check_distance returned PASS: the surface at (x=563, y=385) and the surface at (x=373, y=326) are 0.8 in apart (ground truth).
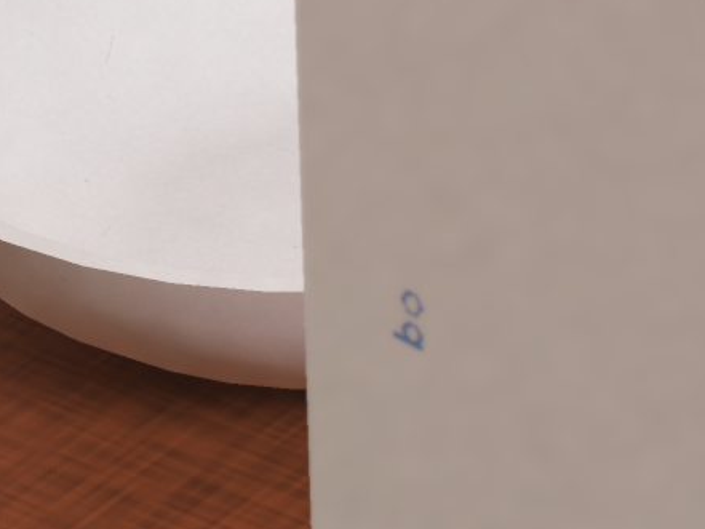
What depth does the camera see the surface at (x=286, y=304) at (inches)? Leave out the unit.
22.2

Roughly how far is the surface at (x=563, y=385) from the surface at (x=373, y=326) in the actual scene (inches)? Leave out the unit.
0.8

